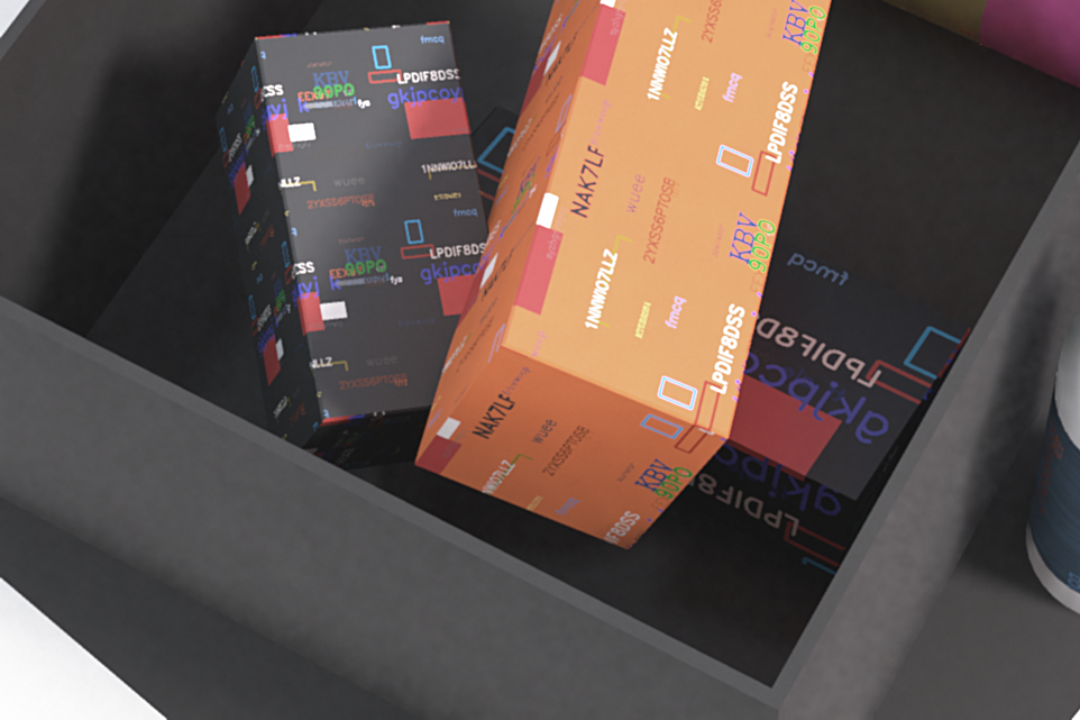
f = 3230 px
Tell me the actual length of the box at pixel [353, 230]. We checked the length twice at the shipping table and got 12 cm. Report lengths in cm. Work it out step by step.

Real size ≈ 12.0 cm, as given
No estimate is needed, so the answer is 12.0 cm.
